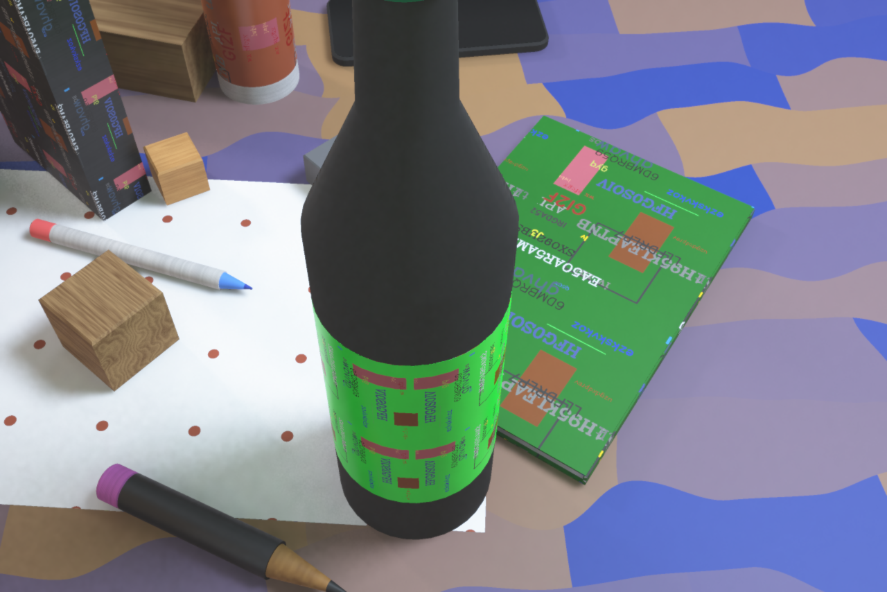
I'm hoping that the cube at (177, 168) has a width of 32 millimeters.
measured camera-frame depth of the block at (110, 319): 478 millimeters.
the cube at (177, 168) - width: 31 millimeters.
